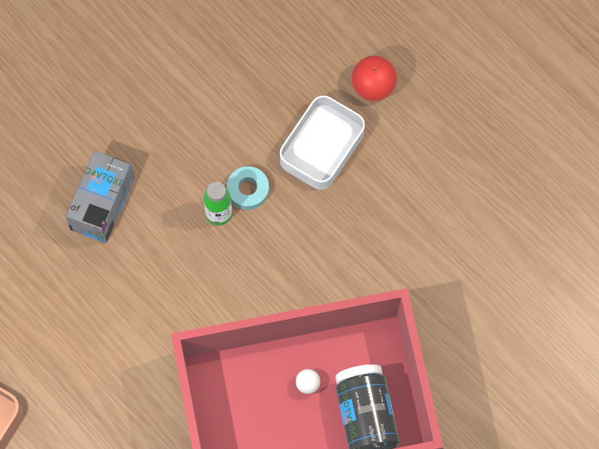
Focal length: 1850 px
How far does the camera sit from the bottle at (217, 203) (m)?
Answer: 3
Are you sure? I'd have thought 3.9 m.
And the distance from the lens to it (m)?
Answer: 3
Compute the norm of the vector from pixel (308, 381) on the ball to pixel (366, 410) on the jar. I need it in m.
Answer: 0.12
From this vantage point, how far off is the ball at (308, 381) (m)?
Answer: 2.97
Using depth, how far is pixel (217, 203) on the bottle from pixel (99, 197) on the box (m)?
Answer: 0.19
